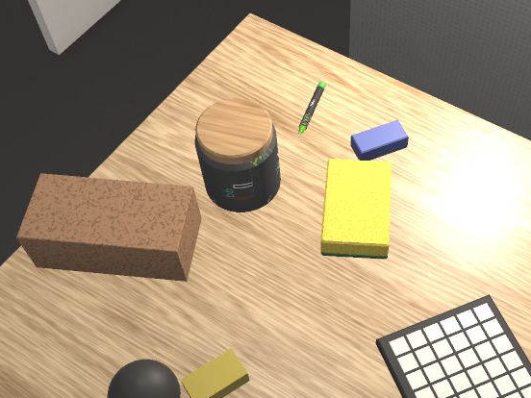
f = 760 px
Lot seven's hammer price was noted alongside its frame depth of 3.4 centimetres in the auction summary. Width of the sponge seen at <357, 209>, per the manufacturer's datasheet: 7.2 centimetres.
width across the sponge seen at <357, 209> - 7.2 centimetres
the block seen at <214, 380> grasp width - 3.5 centimetres
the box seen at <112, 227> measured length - 17.7 centimetres
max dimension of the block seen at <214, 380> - 5.6 centimetres
